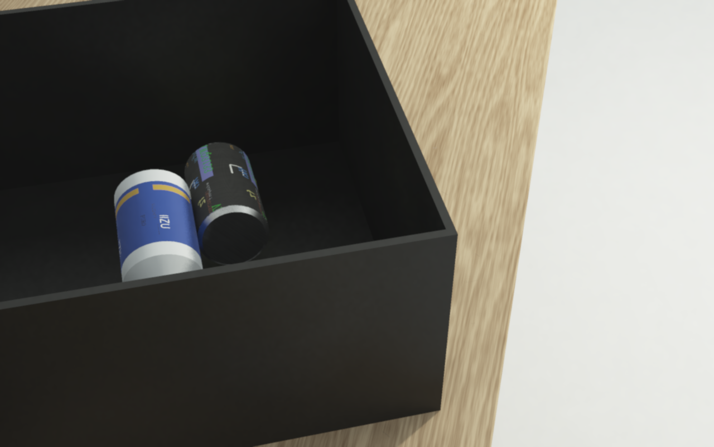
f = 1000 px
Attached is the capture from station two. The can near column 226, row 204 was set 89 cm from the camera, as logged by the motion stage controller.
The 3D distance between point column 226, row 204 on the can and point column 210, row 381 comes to 17.1 cm.
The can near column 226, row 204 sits 89 cm from the camera.
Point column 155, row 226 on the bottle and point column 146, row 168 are 29.2 cm apart.
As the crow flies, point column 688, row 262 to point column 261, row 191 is 129.8 cm.
